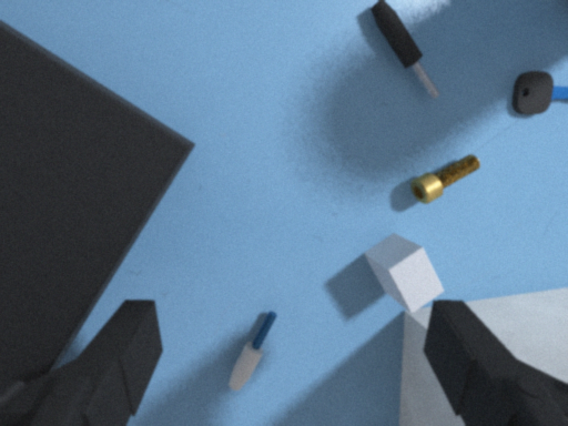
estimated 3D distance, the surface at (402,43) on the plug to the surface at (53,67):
11.9 cm
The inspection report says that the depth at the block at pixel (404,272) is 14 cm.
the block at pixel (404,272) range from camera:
14 cm
